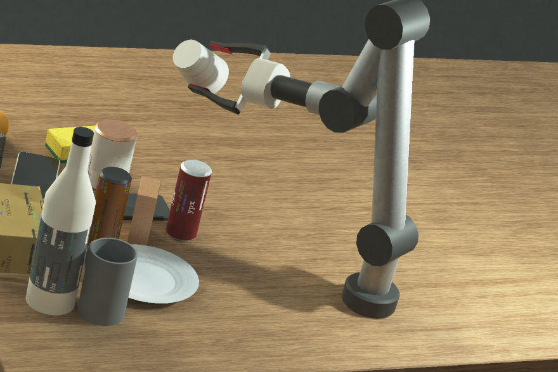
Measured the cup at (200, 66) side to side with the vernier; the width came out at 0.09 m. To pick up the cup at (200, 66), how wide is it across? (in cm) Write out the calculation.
Actual span ~ 9.0 cm (as stated)
No estimate is needed, so the answer is 9.0 cm.
